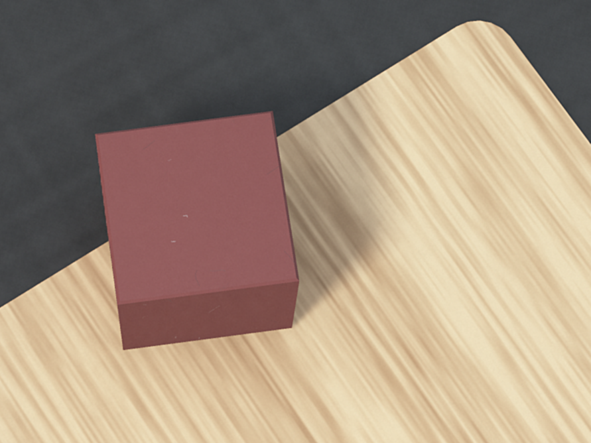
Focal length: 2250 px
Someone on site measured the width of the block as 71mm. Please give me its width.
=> 71mm
